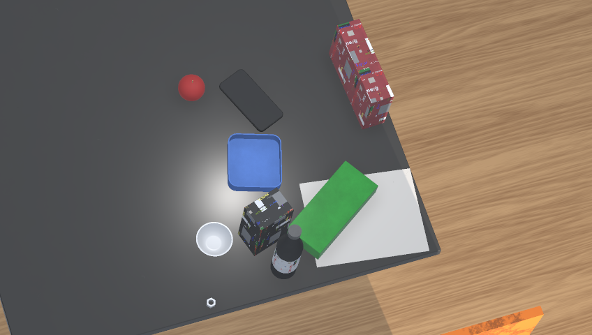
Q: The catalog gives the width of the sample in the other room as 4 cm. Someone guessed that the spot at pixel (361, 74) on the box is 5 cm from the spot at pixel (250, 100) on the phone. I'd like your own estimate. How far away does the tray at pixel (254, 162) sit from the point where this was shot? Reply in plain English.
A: The distance from the camera to the tray at pixel (254, 162) is 472 cm.
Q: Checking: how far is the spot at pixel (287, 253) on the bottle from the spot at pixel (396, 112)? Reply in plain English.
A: The distance from the spot at pixel (287, 253) on the bottle to the spot at pixel (396, 112) is 115 cm.
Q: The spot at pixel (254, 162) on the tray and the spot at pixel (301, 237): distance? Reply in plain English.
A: The spot at pixel (254, 162) on the tray and the spot at pixel (301, 237) are 23 cm apart.
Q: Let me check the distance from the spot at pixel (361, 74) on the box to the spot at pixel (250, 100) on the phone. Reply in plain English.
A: Measured point to point, the spot at pixel (361, 74) on the box and the spot at pixel (250, 100) on the phone are 28 cm apart.
